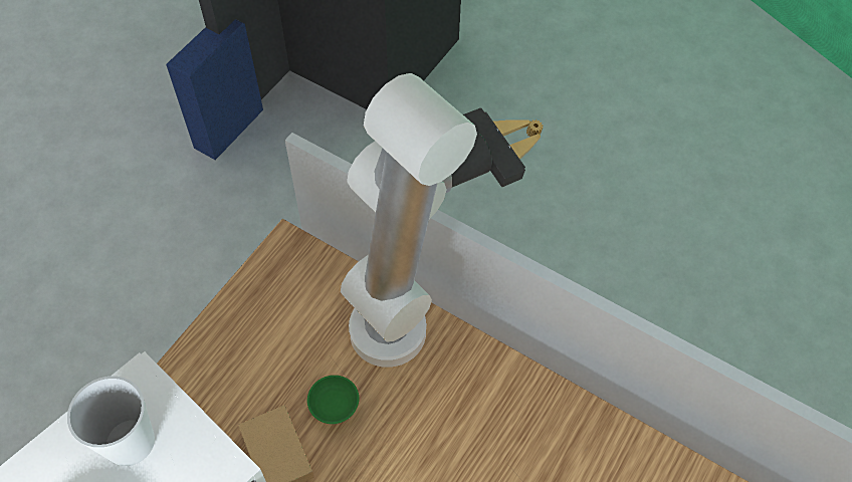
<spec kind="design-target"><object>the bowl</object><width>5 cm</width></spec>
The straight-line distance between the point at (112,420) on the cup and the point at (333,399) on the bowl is 46 cm.
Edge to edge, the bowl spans 8 cm.
